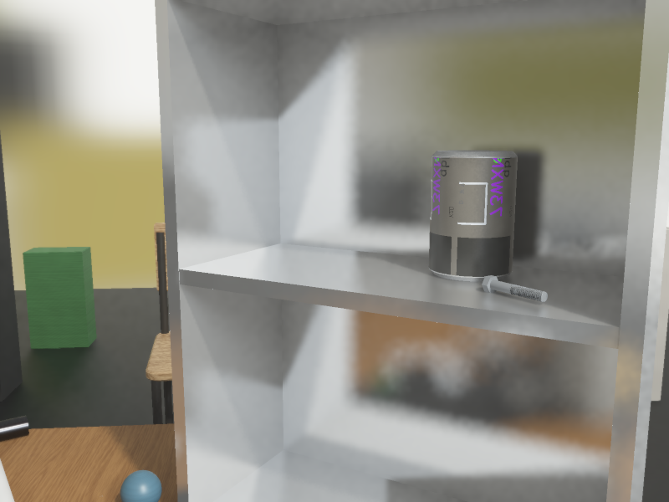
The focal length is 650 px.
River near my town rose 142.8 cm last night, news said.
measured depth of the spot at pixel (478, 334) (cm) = 65.3
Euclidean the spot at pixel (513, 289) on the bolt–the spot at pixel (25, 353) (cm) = 351.5
